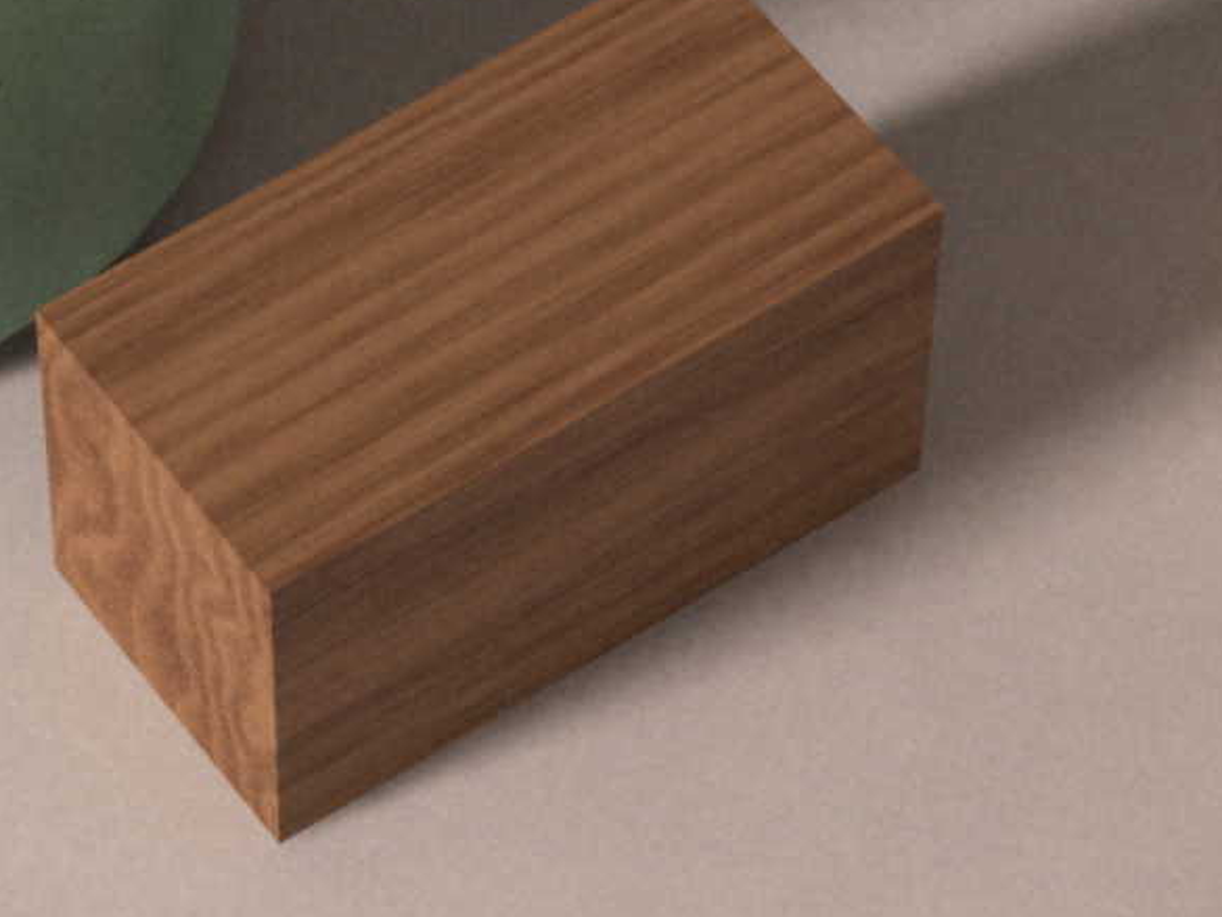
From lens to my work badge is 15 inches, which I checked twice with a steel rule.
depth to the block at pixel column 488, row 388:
22.9 inches
